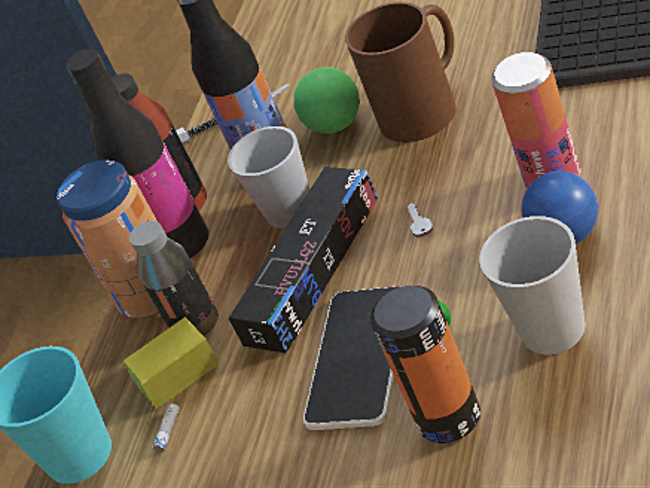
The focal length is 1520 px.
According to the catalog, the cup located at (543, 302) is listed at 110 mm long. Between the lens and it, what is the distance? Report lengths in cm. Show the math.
Physical size = 11.0 cm (your figure)
Endpoints: (523, 219), (540, 353)
Size in pixels = √((540 - 523)² + (353 - 219)²) = 135 px
Distance = focal length × physical size / size in pixels = 1520 × 11.0 / 135 = 123.9 cm
